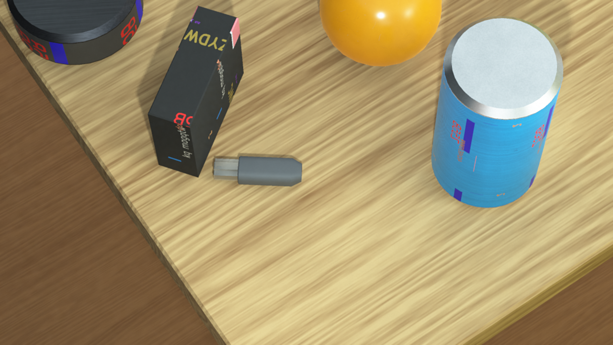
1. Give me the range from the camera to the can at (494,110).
Its depth is about 83.3 centimetres.
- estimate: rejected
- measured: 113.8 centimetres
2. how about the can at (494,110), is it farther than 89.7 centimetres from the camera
yes
